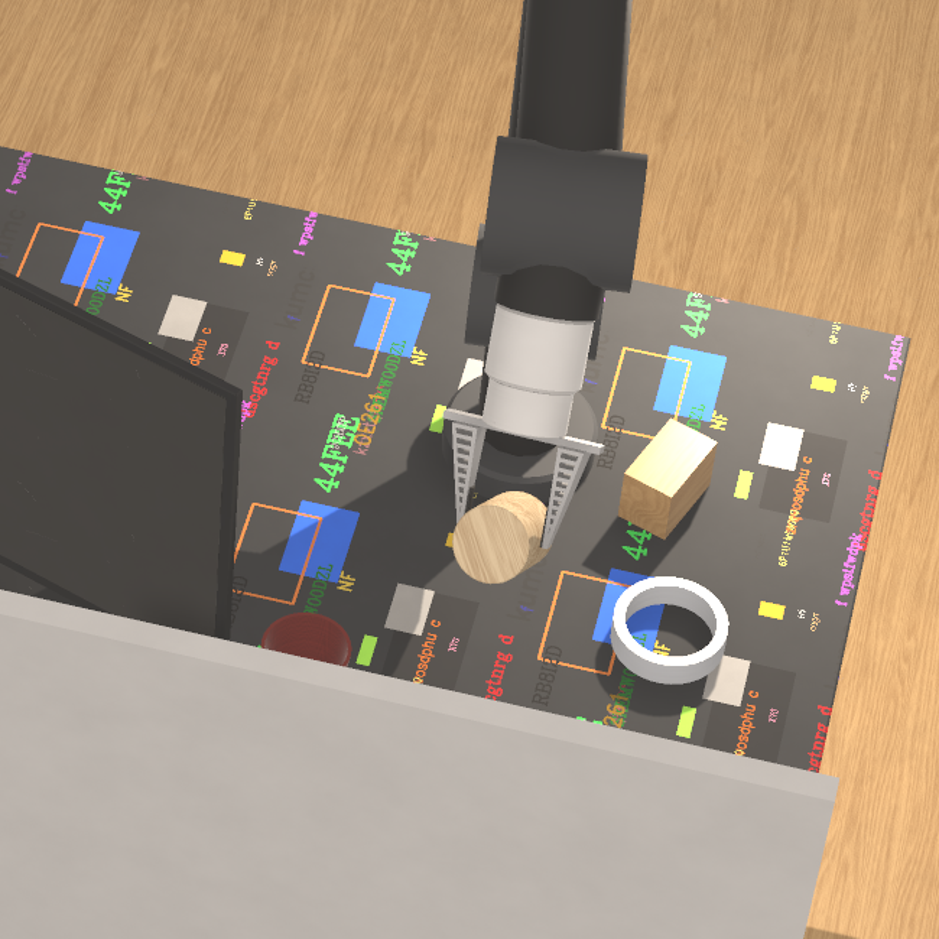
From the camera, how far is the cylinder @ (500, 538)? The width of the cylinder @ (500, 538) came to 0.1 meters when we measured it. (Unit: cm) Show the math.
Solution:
Real size: about 10.0 cm (as stated)
Edge pixels: (458, 563), (545, 511)
Size in the image = sqrt((545 - 458)^2 + (563 - 511)^2) = 101 px
Focal length: about 4200 px
Depth = focal length * real size / size in the image = 4200 * 10.0 / 101 = 415.8 cm
